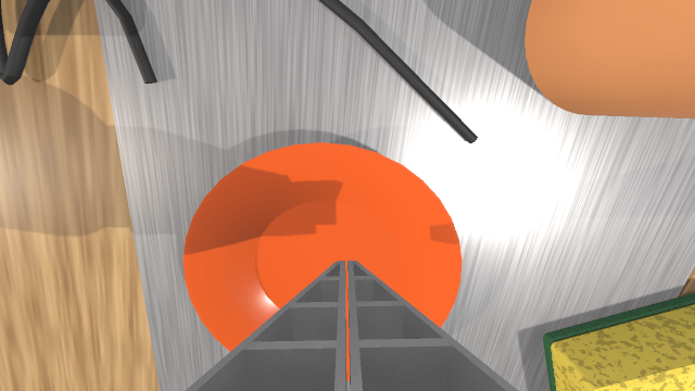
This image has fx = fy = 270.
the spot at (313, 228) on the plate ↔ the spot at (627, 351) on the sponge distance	18.8 centimetres.
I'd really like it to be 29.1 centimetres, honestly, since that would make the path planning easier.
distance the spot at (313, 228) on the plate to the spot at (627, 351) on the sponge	18.8 centimetres.
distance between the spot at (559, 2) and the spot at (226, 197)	15.7 centimetres.
